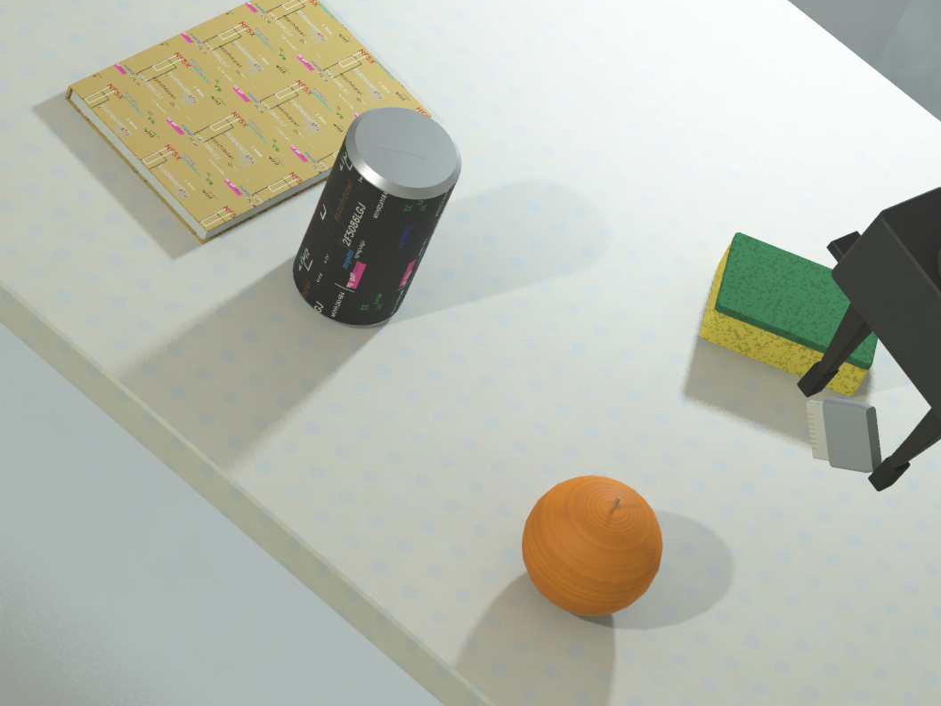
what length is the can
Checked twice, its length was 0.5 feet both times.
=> 0.5 feet
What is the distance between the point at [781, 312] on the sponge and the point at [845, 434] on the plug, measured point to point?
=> about 1.4 feet
